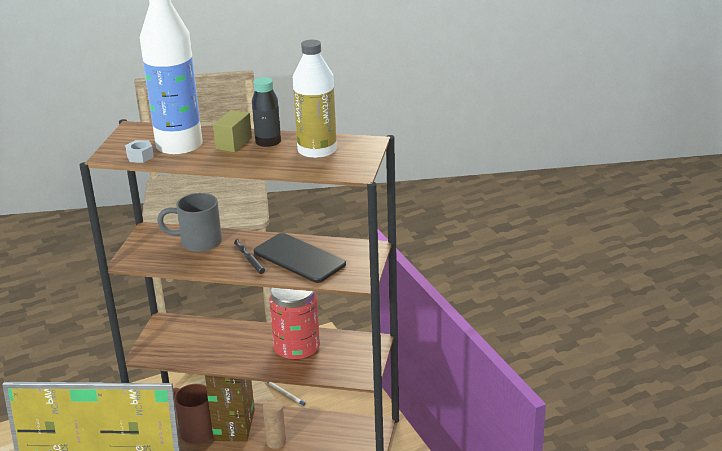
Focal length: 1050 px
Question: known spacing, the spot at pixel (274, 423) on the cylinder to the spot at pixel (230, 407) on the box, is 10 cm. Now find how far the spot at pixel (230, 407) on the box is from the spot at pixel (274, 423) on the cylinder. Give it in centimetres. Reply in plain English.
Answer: Measured in 3D, the distance from the spot at pixel (274, 423) on the cylinder to the spot at pixel (230, 407) on the box is 10 cm.

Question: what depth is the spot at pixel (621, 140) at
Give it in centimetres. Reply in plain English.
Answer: Measured from the camera, the spot at pixel (621, 140) is 551 cm away.

